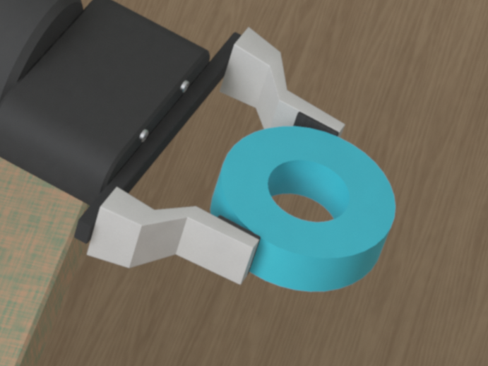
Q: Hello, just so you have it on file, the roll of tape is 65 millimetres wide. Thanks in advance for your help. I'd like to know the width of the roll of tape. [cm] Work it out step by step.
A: True size ≈ 6.5 cm, as given
Answer: 6.5 cm
